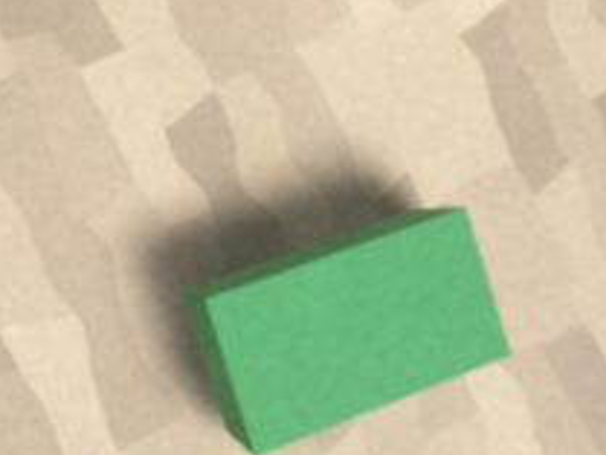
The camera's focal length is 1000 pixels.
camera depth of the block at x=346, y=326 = 7.2 in
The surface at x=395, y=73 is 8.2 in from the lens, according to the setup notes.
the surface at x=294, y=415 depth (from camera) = 7.1 in
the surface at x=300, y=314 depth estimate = 7.1 in
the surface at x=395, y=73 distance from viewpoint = 8.2 in
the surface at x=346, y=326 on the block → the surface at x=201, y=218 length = 1.4 in
